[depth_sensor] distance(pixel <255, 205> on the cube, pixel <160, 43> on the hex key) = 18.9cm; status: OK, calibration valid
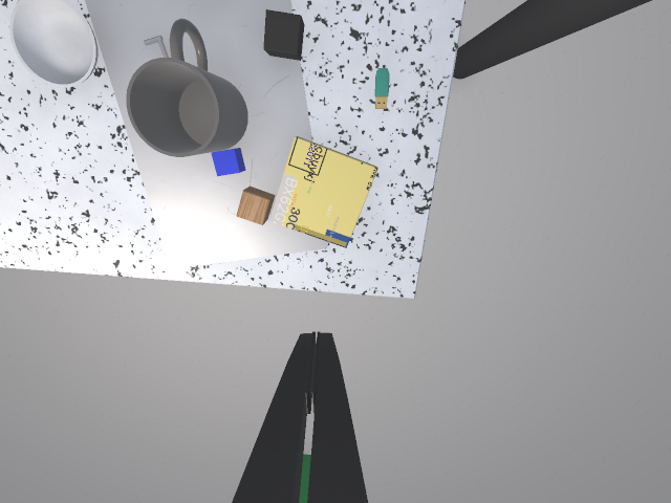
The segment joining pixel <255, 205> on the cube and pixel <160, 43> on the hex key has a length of 18.9cm.
